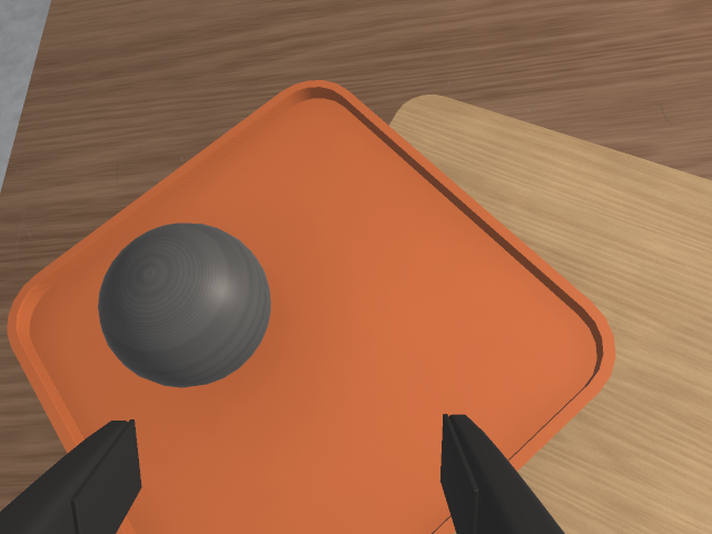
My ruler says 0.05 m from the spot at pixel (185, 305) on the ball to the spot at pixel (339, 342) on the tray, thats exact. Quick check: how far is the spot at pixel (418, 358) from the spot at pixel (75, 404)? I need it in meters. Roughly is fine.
About 0.1 m.
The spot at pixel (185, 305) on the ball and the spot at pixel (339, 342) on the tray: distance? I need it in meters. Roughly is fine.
0.05 m.
